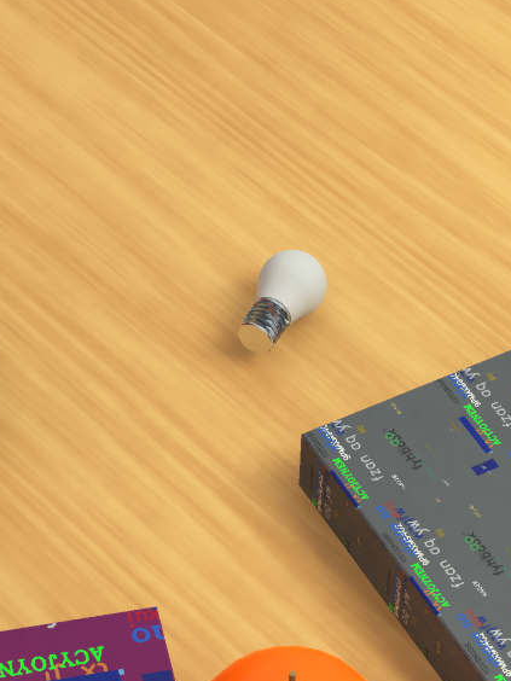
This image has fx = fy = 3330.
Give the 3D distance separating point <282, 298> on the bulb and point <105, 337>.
The distance is about 0.08 meters.
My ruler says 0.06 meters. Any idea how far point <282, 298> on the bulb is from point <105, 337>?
0.06 meters
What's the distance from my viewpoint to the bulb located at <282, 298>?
1.08 meters from the camera.
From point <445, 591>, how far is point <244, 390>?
Straight line: 0.12 meters.
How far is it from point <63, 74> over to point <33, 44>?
I get 0.02 meters.
